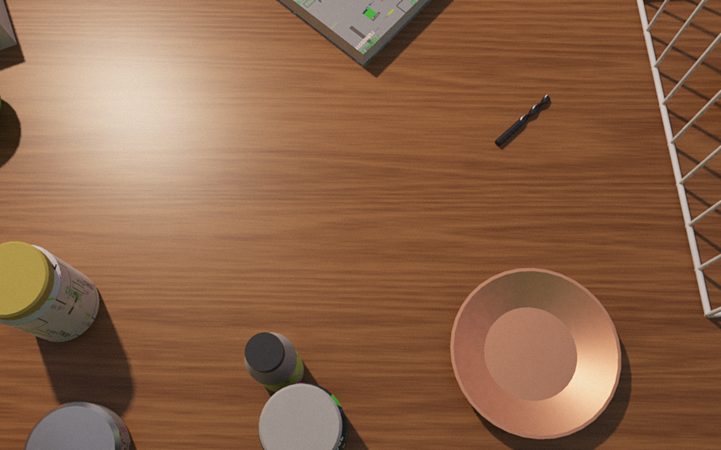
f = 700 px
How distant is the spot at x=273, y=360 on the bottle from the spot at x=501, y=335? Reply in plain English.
About 237 mm.
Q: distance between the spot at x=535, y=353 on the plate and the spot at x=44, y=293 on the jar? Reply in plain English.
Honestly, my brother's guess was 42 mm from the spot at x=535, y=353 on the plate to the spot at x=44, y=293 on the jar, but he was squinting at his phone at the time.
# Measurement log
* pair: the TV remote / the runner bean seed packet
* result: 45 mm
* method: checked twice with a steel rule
I get 437 mm.
